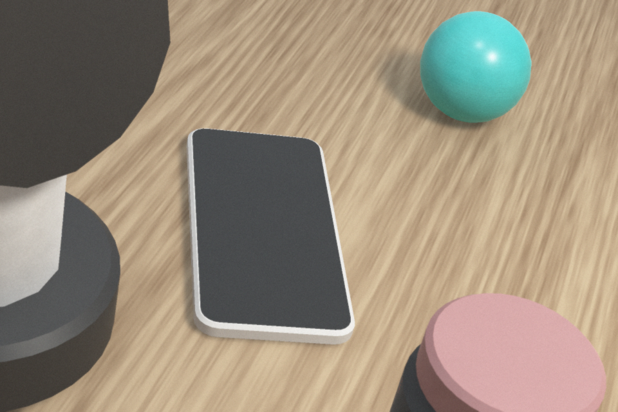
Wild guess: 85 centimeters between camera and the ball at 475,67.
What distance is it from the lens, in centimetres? That's 63.7 centimeters.
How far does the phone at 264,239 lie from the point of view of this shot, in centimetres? I'd say 55.1 centimeters.
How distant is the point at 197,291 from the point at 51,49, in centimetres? Approximately 16.9 centimeters.
